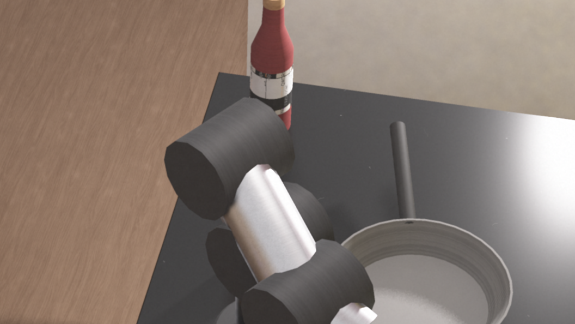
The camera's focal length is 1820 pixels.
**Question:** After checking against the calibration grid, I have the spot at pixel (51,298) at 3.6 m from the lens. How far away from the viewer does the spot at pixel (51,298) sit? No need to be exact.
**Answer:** 3.6 m

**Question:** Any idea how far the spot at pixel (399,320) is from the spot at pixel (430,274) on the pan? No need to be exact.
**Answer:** about 0.1 m

